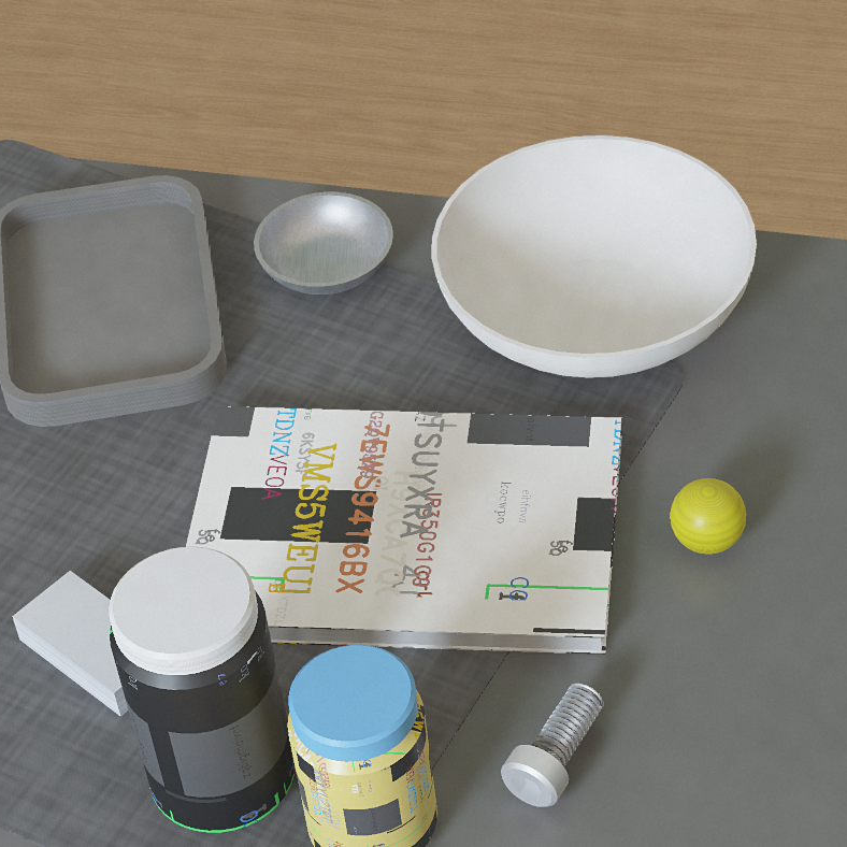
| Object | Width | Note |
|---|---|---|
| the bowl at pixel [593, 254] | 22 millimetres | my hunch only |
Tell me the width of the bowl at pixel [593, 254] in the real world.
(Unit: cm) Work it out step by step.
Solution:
Distance ≈ 139.1 cm
Opposite edges: (432, 256), (754, 256)
Span in the image = 754 − 432 = 322 px
Focal length ≈ 2450 px
Real span = distance × span in the image / focal length = 139.1 × 322 / 2450 = 18.3 cm
